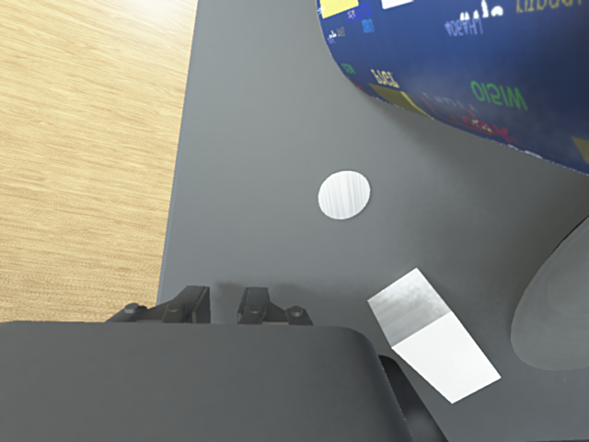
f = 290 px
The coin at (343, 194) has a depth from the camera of 0.128 m.
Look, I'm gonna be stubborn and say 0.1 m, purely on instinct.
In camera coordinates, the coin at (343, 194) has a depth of 0.128 m.
